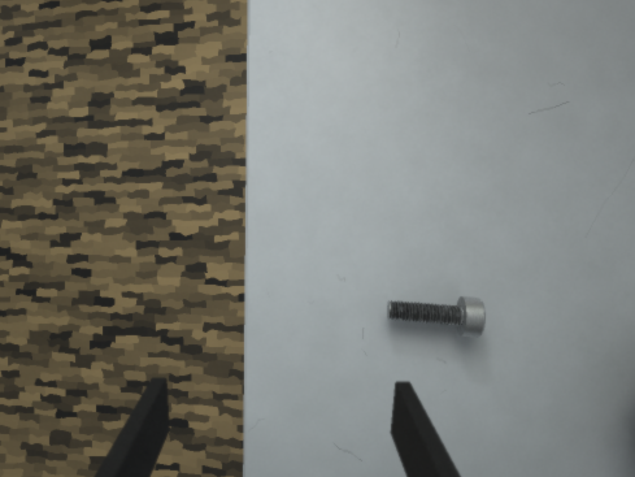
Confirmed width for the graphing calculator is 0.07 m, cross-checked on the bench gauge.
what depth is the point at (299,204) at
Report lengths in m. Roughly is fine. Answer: 0.21 m
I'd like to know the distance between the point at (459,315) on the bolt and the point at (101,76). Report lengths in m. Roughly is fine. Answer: 1 m
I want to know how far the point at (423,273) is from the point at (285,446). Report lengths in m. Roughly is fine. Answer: 0.12 m
